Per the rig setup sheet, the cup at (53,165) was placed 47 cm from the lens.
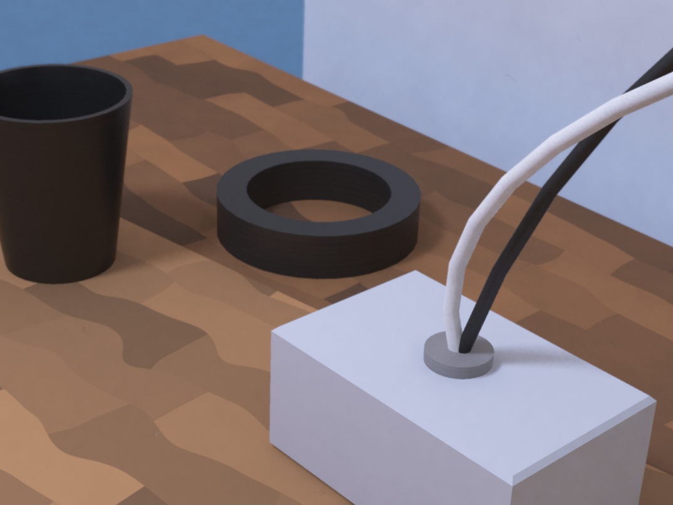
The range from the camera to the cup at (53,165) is 47 cm.
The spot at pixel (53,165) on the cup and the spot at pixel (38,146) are 1 cm apart.
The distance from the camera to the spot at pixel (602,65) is 66 cm.
